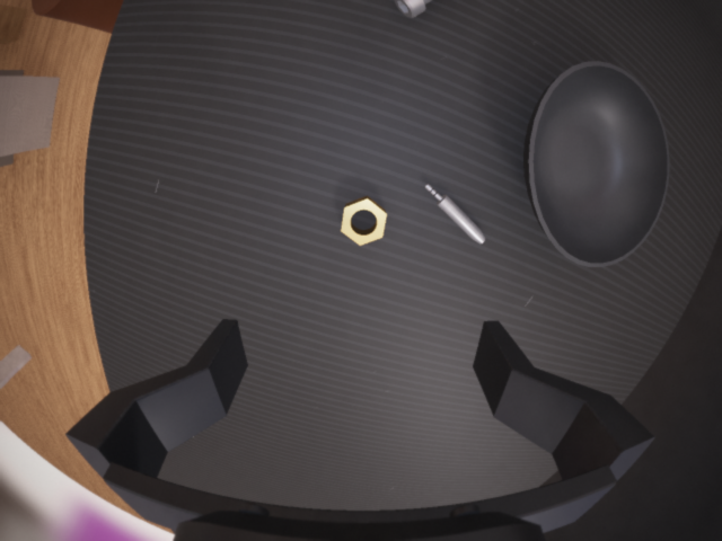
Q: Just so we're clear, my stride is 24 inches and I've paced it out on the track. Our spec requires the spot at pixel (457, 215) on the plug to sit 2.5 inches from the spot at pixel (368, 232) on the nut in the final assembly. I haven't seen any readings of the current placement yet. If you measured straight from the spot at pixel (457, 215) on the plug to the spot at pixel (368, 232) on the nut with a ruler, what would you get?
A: 2.3 inches
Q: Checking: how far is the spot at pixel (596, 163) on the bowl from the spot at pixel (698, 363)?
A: 17 inches
